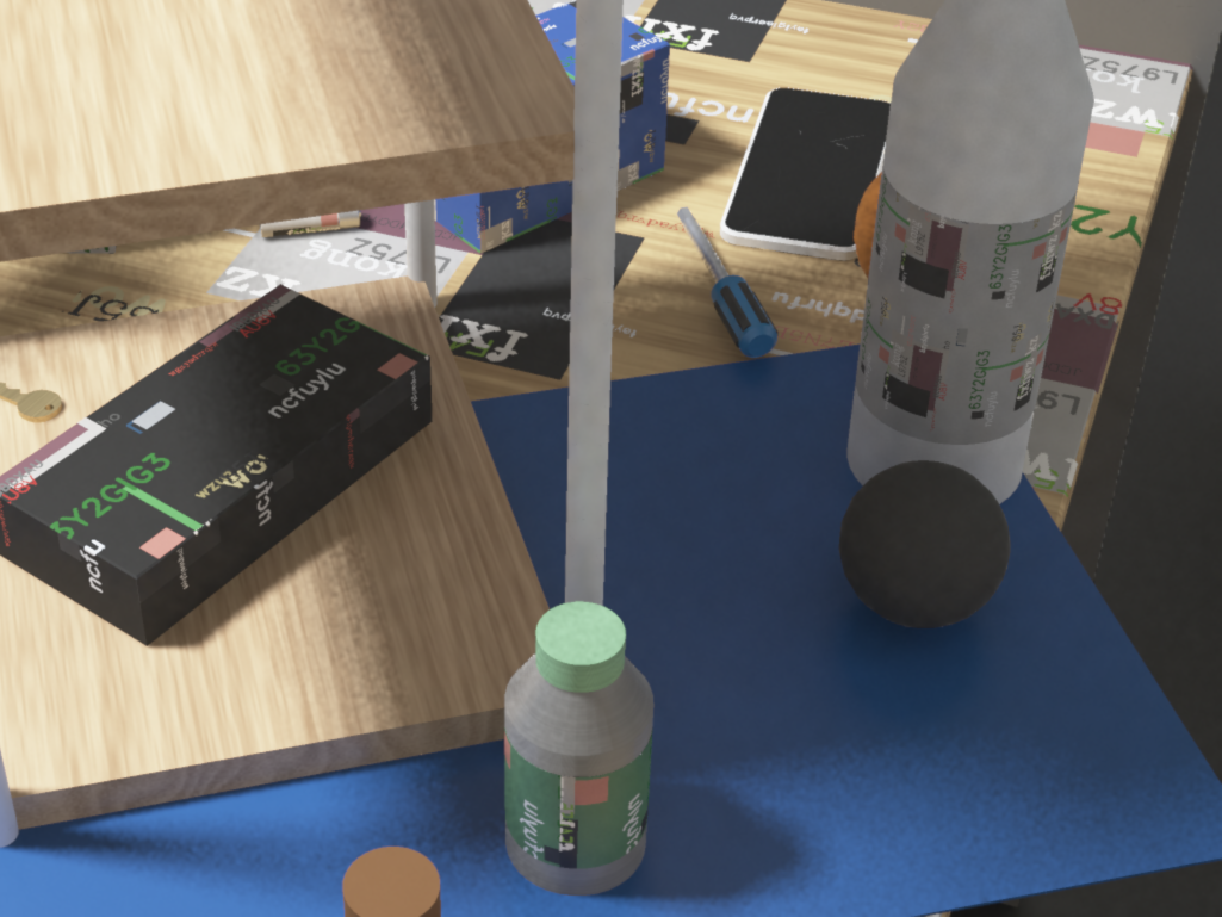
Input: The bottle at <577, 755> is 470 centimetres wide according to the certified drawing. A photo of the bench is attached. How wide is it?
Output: That 470 centimetres doesn't fit this picture. I'd estimate 5 centimetres.
